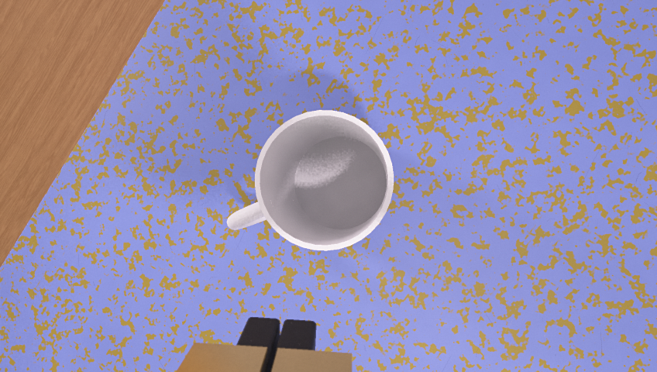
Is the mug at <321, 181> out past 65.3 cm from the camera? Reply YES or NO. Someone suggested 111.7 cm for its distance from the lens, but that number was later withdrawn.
NO
